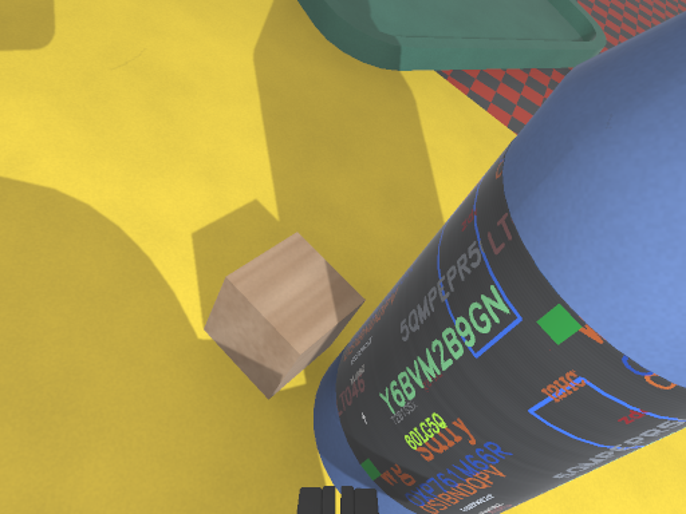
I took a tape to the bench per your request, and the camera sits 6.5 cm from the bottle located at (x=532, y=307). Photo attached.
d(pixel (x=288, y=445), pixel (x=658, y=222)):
7.9 cm
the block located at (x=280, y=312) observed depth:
10.4 cm
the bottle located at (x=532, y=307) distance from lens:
6.5 cm
